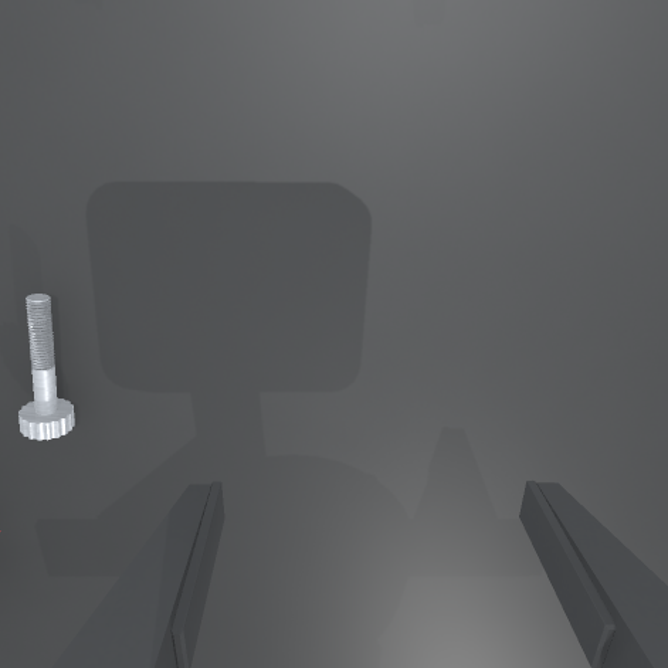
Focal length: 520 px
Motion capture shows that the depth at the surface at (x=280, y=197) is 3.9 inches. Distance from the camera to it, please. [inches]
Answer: 3.9 inches
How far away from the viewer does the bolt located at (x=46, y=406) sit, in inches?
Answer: 4.3 inches
